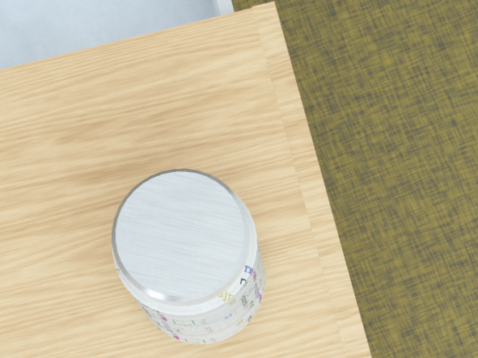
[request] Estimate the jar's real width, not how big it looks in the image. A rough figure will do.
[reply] 6 cm
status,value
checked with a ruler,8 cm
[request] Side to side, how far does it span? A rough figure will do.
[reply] 8 cm
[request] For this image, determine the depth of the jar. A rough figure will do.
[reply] 69 cm
